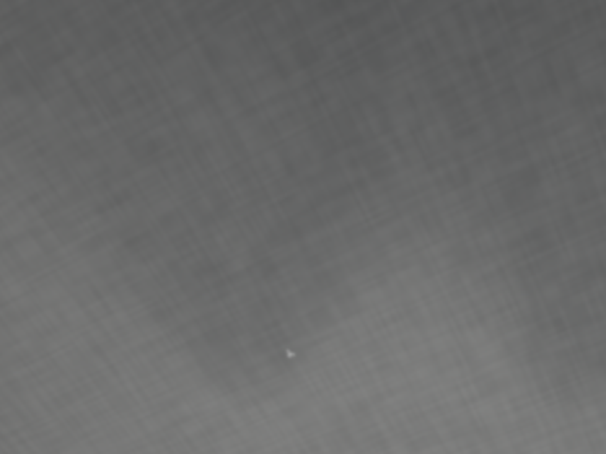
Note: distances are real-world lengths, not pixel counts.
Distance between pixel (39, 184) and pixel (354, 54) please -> It's about 81 millimetres.
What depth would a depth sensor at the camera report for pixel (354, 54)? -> The camera is 131 millimetres from pixel (354, 54).
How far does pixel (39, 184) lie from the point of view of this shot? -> About 153 millimetres from the camera.
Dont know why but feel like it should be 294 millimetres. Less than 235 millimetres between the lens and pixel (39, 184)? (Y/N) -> Y
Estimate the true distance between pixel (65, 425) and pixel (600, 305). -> Looks like 148 millimetres.
